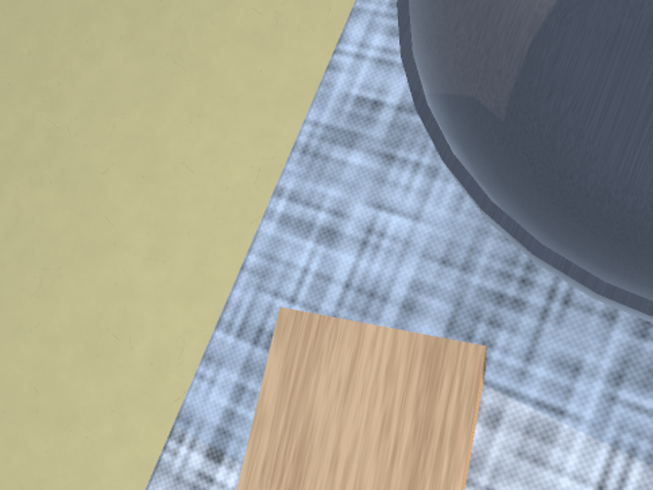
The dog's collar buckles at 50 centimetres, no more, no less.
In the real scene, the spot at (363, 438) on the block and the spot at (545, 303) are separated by 8.2 centimetres, point to point.
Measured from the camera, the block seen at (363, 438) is 14.9 centimetres away.
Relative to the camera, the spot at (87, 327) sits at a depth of 122.2 centimetres.
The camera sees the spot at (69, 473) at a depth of 114.4 centimetres.
